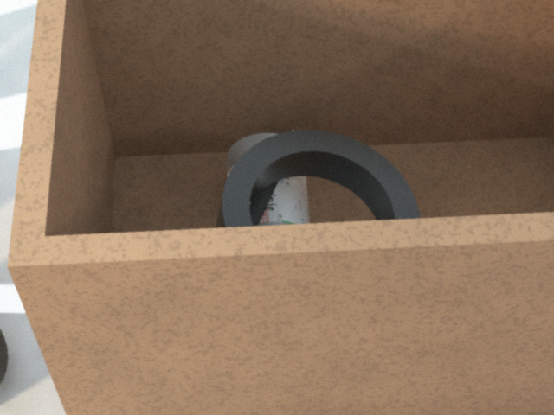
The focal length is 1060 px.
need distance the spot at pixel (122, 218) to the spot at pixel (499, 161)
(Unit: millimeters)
They're about 233 mm apart.
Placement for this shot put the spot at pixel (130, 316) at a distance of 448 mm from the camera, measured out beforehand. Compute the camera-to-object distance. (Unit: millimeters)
According to the information above, 448 mm.
